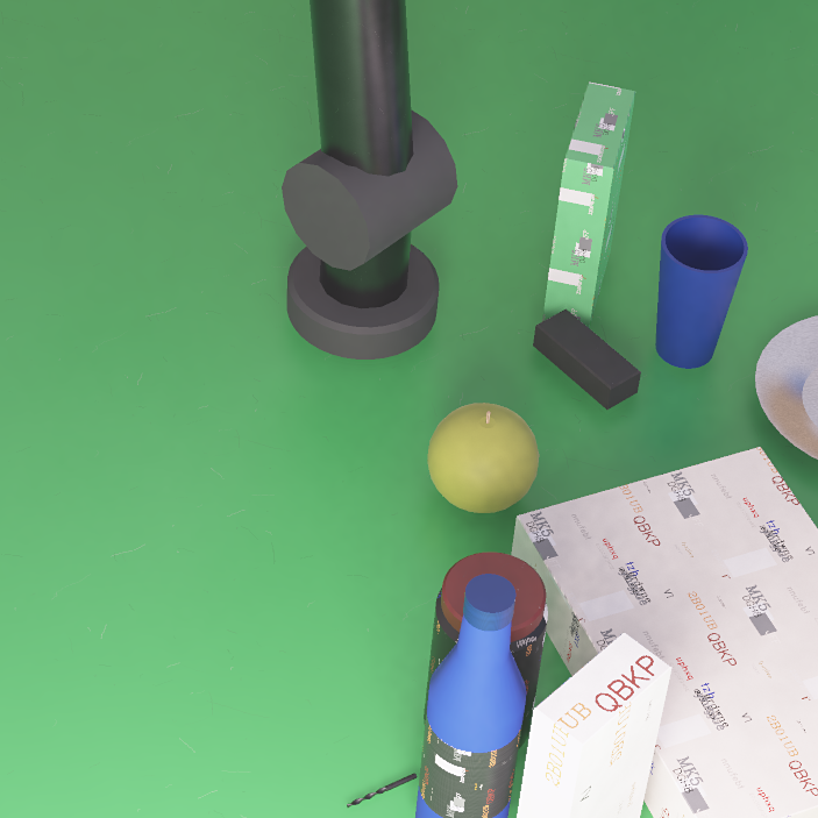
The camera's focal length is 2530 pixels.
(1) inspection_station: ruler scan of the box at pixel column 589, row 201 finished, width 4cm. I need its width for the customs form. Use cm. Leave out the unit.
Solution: 4
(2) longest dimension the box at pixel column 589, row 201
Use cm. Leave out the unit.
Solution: 17
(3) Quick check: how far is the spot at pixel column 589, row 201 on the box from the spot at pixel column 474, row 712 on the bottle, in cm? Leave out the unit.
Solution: 47
